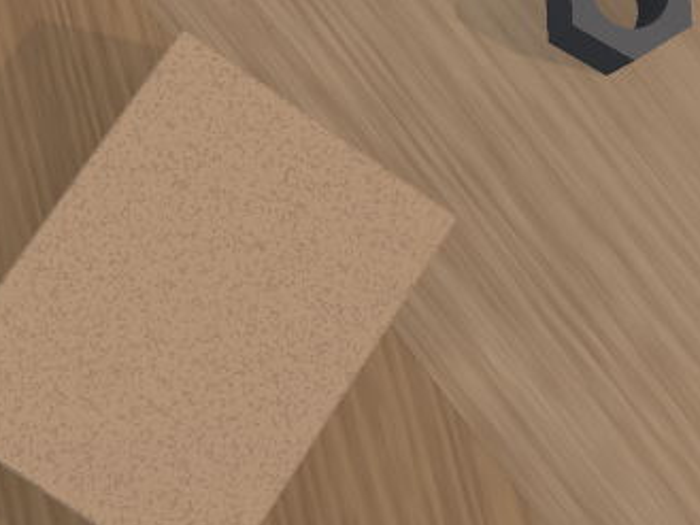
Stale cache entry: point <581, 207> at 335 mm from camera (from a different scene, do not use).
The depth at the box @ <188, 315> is 230 mm.
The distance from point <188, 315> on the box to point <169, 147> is 39 mm.
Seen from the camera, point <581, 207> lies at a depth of 274 mm.
